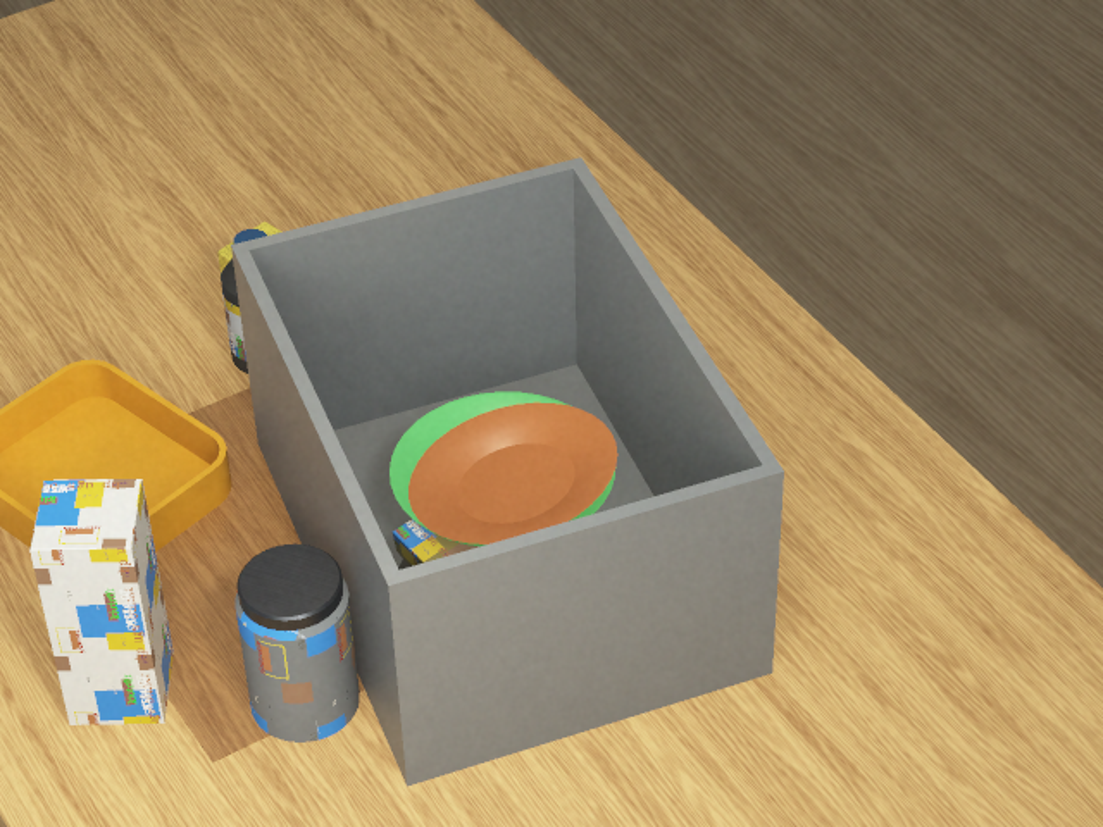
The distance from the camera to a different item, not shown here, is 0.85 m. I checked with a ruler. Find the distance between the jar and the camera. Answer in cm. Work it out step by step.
True span ≈ 15.4 cm
Edges: (283, 545), (313, 739)
Span in pixels = √((313 - 283)² + (739 - 545)²) = 196 px
Focal length ≈ 2580 px
Distance = focal length · true span / span in pixels = 2580 · 15.4 / 196 = 202.7 cm
